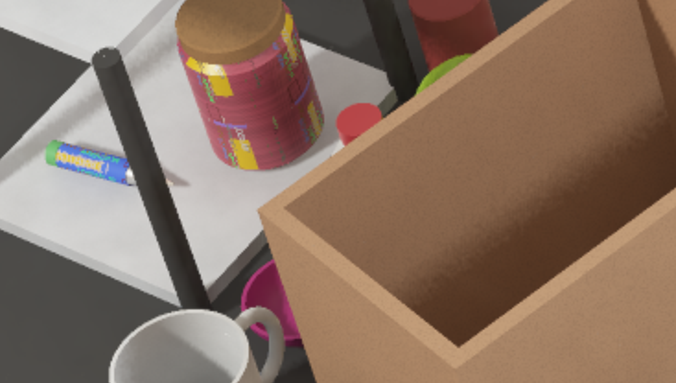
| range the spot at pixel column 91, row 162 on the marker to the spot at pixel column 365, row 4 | 22 centimeters |
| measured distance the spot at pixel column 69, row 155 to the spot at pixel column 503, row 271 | 36 centimeters |
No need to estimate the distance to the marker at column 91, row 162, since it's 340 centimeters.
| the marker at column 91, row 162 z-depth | 340 centimeters |
